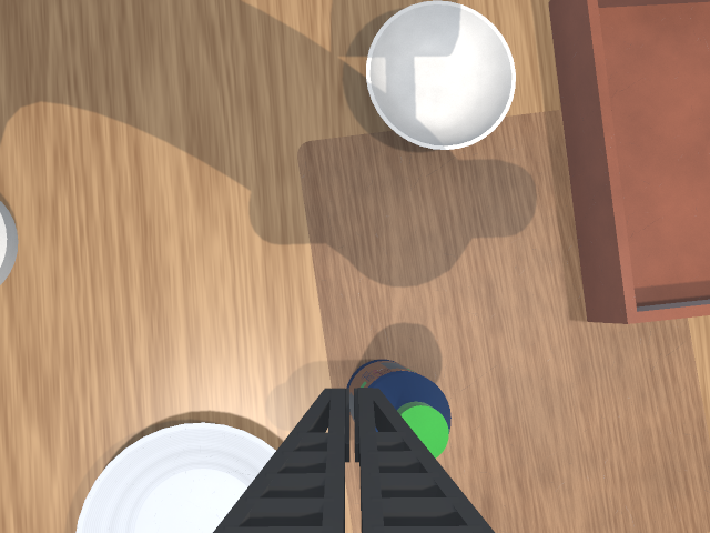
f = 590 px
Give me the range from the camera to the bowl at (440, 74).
~46.4 cm
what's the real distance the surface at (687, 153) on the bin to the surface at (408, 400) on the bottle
~32.7 cm
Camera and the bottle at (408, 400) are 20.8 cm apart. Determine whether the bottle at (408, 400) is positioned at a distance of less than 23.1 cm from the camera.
Yes
